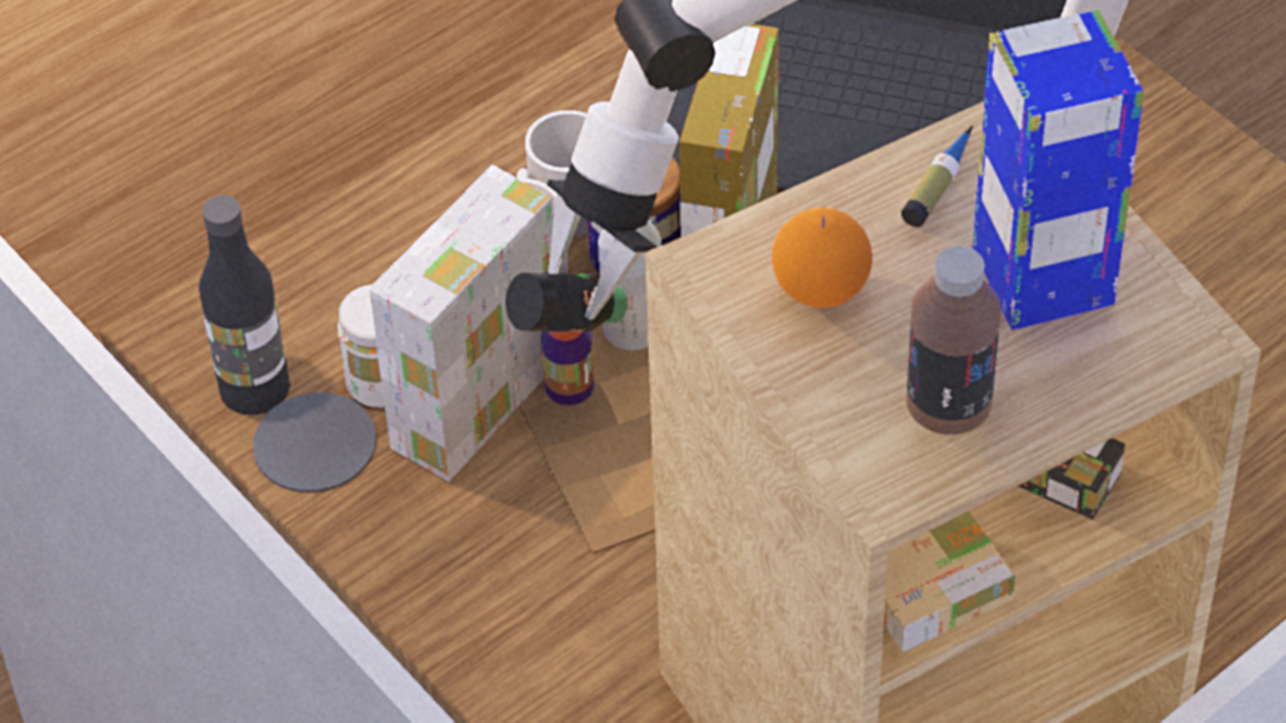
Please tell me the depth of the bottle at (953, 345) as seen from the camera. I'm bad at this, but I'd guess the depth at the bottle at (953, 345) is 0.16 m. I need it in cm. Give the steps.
Physical size ~ 5.5 cm
Edge pixels: (909, 337), (998, 343)
Size in pixels = sqrt((998 - 909)**2 + (343 - 337)**2) = 89 px
Focal length ~ 3090 px
Depth = focal length * physical size / size in pixels = 3090 * 5.5 / 89 = 191.0 cm
